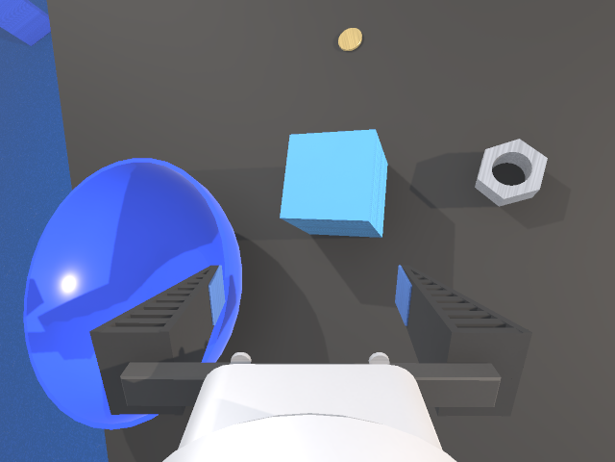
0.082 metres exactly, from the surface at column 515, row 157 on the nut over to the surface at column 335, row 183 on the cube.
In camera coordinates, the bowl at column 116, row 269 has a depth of 0.22 metres.
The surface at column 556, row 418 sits 0.139 metres from the camera.
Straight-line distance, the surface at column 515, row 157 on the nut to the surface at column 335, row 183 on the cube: 0.082 metres.
